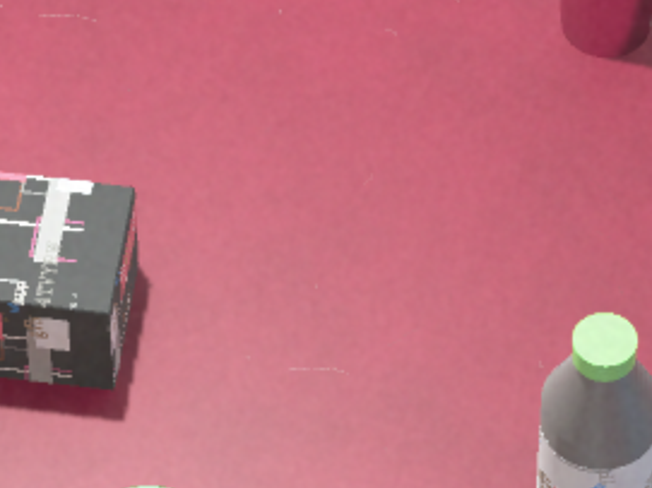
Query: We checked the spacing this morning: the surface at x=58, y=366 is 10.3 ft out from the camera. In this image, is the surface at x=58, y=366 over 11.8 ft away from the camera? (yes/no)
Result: no
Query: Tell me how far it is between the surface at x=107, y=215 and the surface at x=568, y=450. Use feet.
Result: 1 ft
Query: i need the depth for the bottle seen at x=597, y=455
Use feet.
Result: 9.8 ft
